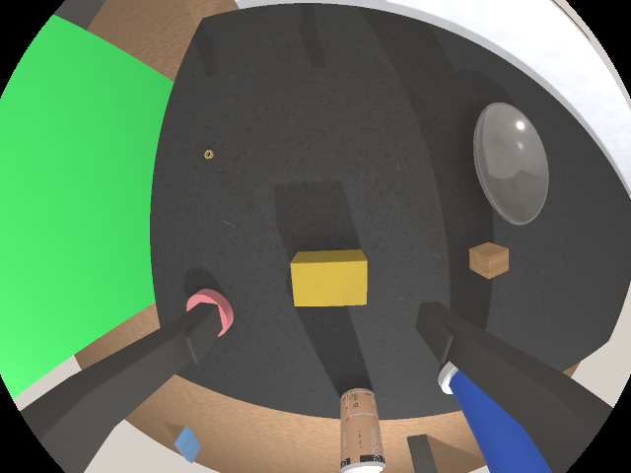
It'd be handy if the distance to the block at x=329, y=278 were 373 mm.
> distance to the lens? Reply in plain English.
Seen from the camera, the block at x=329, y=278 lies at a depth of 190 mm.
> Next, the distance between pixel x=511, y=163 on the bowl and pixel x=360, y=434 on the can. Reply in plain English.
In the real scene, pixel x=511, y=163 on the bowl and pixel x=360, y=434 on the can are separated by 396 mm, point to point.
